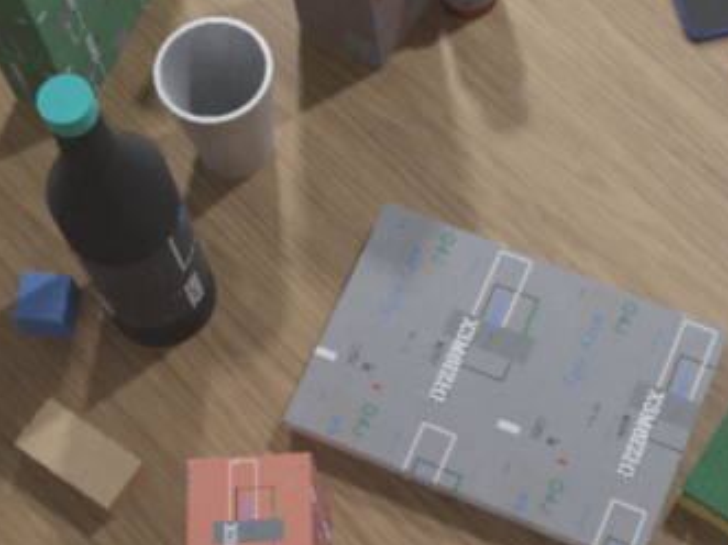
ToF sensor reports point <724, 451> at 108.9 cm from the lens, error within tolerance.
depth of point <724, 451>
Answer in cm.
108.9 cm.
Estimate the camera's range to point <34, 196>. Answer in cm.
121.9 cm.
